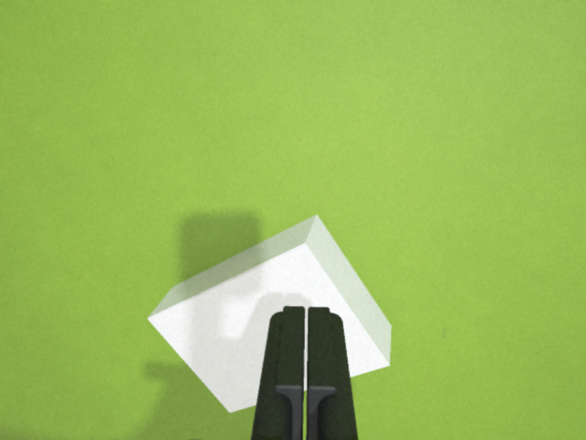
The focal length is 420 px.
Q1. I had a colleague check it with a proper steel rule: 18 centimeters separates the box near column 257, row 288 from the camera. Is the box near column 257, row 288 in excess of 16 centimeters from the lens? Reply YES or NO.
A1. YES.

